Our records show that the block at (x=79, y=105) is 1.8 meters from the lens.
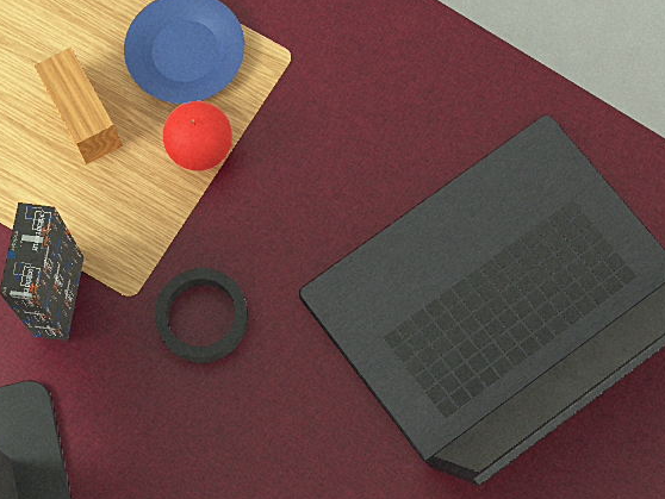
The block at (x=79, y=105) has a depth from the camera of 1.8 meters.
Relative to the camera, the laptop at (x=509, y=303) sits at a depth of 1.77 meters.
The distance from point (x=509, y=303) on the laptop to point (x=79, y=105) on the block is 0.52 meters.
